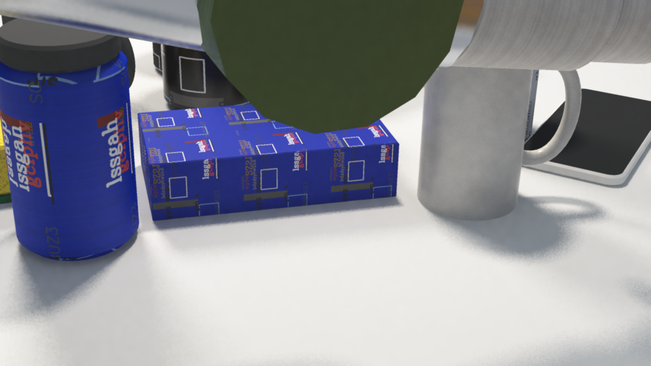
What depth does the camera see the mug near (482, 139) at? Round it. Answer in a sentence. The mug near (482, 139) is at a depth of 59 cm.
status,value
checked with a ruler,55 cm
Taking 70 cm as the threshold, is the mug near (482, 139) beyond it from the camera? no
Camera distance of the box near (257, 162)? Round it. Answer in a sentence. The depth of the box near (257, 162) is 56 cm.
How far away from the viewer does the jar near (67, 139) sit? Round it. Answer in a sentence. The jar near (67, 139) has a depth from the camera of 49 cm.
